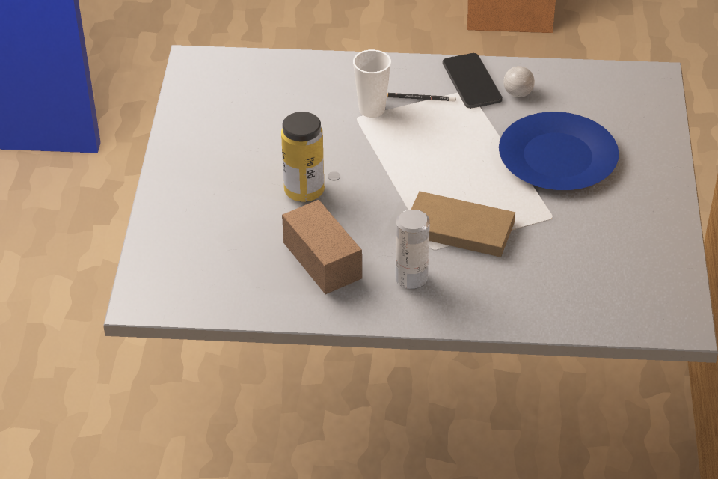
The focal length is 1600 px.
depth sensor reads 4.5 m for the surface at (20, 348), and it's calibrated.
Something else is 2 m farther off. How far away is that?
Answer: It works out to 6.5 m.
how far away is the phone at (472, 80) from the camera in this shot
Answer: It's 3.77 m away.
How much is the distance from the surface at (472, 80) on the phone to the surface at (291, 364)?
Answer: I get 1.09 m.
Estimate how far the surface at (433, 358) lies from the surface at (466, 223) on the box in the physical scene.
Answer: I get 1.14 m.
